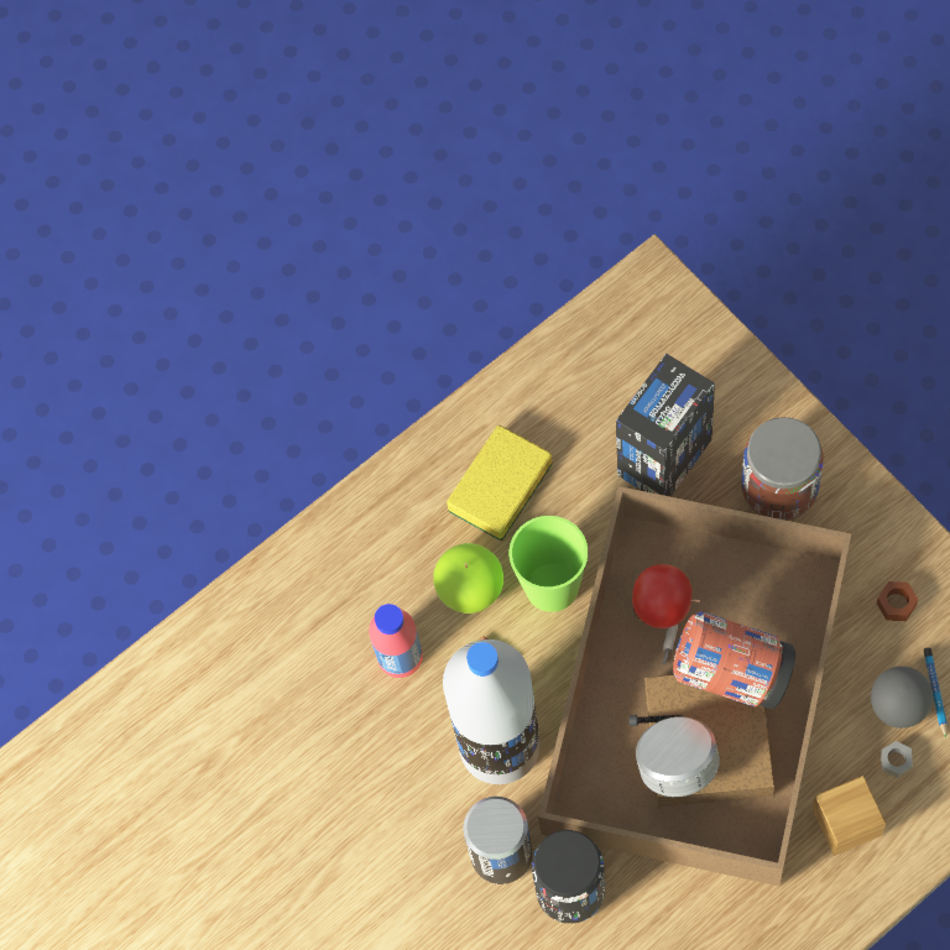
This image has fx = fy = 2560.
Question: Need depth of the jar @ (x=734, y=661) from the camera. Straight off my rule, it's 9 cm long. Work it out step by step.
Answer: True span = 9.0 cm, as given
Edge pixels: (679, 643), (789, 679)
Span in pixels = sqrt((789 - 679)^2 + (679 - 643)^2) = 116 px
Distance from the camera = focal length * true span / span in pixels = 2560 * 9.0 / 116 = 198.6 cm
